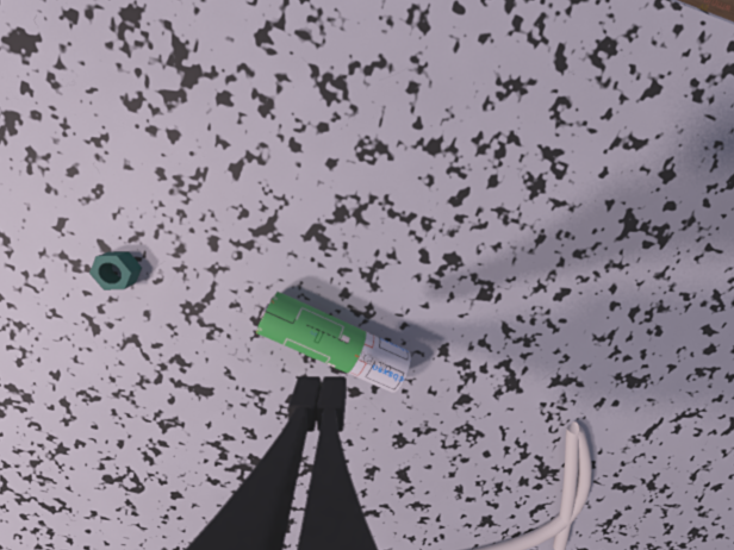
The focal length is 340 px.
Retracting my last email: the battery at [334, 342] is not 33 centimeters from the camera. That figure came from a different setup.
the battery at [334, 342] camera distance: 15 centimeters
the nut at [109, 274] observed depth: 16 centimeters
